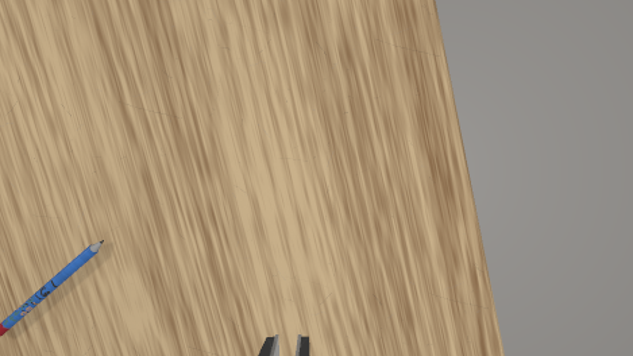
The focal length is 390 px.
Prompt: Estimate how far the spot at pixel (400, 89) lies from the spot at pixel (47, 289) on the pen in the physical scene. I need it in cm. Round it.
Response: 28 centimeters

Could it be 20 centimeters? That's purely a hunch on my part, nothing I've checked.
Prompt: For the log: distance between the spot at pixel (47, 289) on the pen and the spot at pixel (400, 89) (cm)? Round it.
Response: 28 centimeters

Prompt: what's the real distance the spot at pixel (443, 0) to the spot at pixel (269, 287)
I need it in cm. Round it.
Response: 81 centimeters

